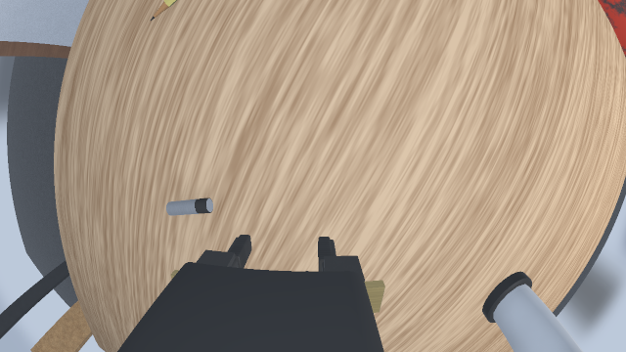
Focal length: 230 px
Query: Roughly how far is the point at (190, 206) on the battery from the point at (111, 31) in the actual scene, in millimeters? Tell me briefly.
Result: It comes to 236 mm.
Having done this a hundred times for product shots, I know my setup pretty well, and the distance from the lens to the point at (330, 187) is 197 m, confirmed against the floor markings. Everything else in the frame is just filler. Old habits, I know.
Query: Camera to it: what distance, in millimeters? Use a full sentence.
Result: It looks closer to 197 mm, so I'd double-check that 197 m.
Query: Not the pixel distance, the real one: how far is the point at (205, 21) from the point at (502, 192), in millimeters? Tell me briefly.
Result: Estimated: 342 mm.
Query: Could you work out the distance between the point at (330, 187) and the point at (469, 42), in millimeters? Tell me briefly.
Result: Around 192 mm, point to point.
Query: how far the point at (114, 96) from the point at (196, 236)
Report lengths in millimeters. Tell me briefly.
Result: 185 mm or so.
